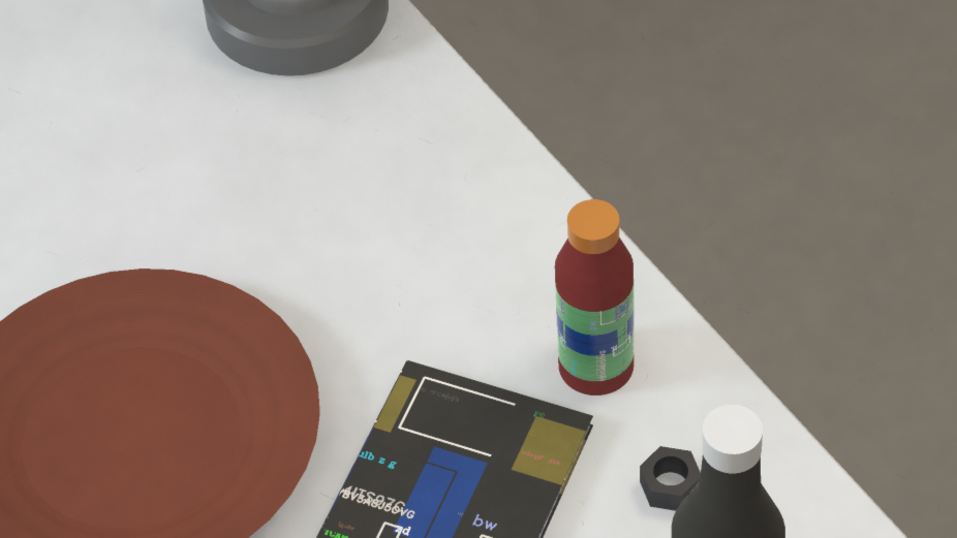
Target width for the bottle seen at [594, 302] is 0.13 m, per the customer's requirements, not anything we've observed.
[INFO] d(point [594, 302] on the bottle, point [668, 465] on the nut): 0.11 m
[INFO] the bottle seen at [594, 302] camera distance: 1.63 m
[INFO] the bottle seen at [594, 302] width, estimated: 0.04 m
